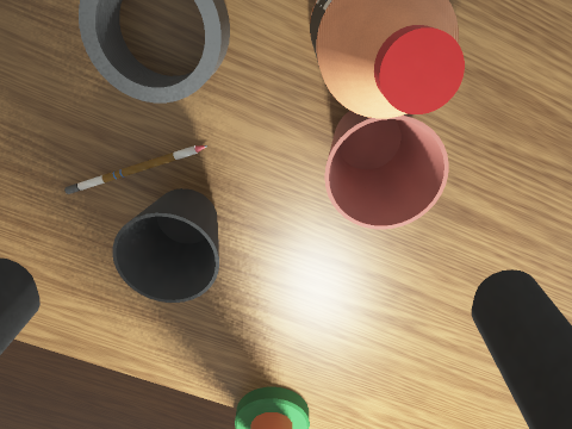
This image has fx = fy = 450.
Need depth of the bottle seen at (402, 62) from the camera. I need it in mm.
158 millimetres

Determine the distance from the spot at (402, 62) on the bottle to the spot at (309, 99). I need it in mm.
225 millimetres

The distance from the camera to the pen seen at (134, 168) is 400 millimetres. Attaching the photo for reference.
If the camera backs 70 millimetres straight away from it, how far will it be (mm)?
470 millimetres

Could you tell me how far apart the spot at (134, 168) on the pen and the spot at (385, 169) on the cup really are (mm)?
223 millimetres

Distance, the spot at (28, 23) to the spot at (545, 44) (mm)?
408 millimetres

